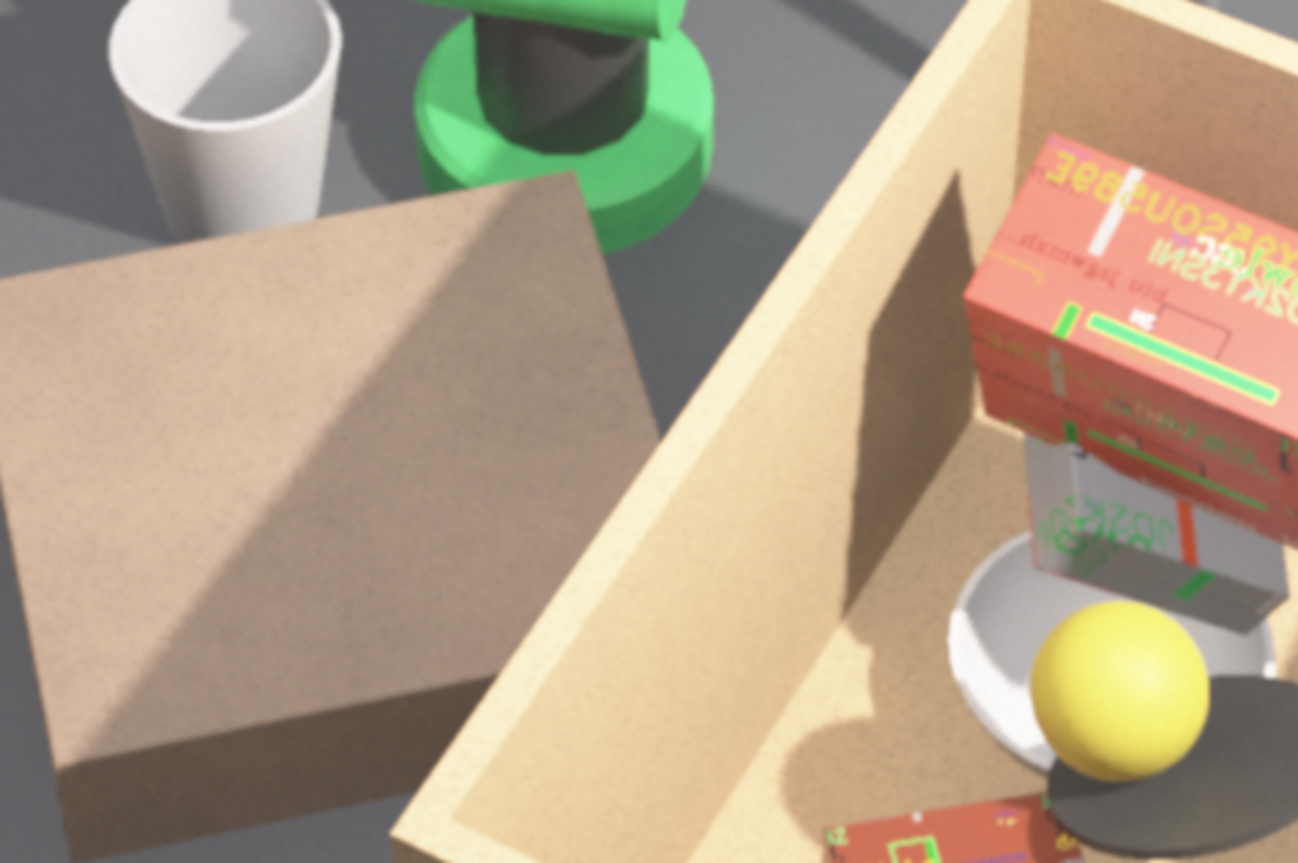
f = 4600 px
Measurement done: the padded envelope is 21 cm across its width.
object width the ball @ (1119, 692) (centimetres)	5
